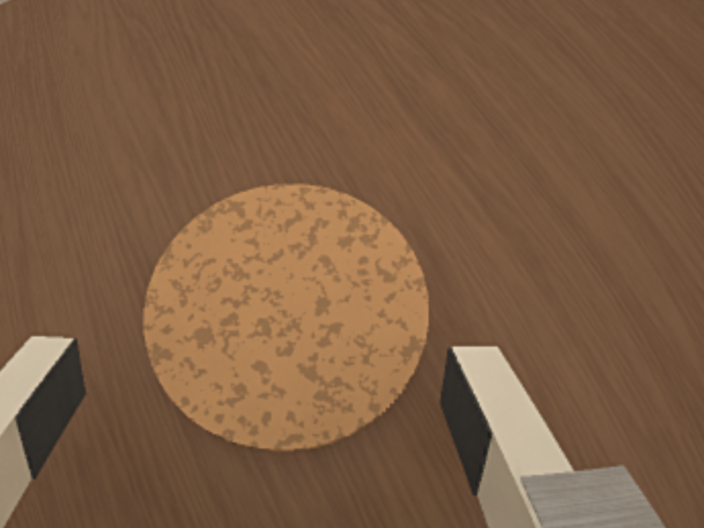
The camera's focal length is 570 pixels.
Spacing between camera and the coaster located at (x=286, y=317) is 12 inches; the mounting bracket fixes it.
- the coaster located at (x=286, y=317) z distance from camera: 12 inches.
